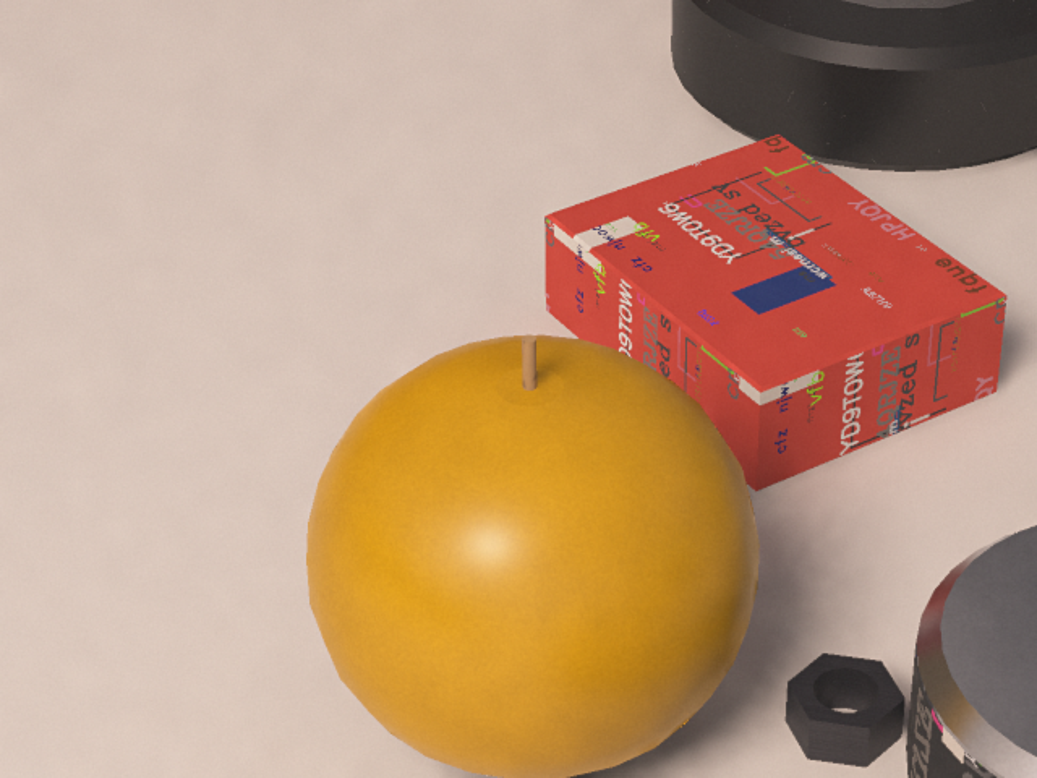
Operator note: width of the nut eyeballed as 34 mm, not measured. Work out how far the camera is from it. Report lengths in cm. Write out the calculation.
Physical span ≈ 2.2 cm
Edges: (787, 702), (902, 718)
Span in the image = √((902 − 787)² + (718 − 702)²) = 116 px
Focal length ≈ 2700 px
Distance from the camera = focal length × physical span / span in the image = 2700 × 2.2 / 116 = 51.2 cm
